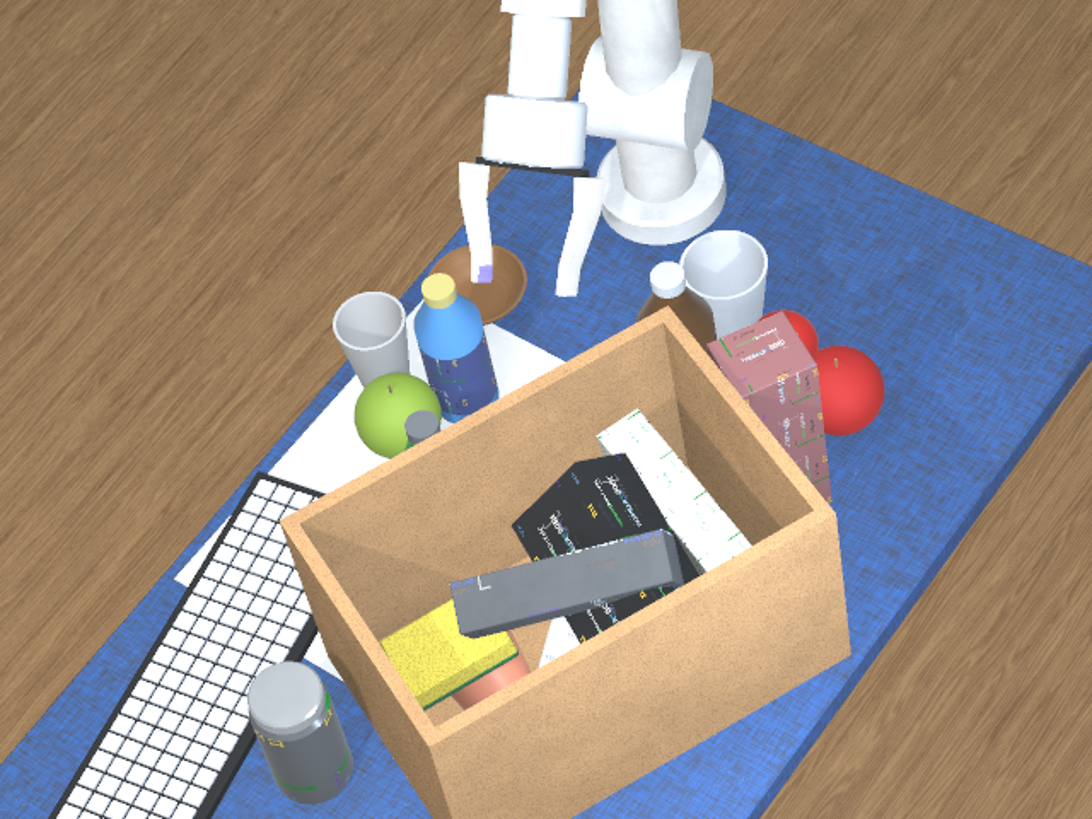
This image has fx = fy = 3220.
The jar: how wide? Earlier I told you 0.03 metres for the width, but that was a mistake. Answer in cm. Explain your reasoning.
Distance from the camera ≈ 268.8 cm
Edge pixels: (261, 748), (337, 717)
Size in the image = √((337 − 261)² + (748 − 717)²) = 82 px
Physical size = distance from the camera × size in the image ÷ focal length = 268.8 × 82 ÷ 3220 = 6.8 cm
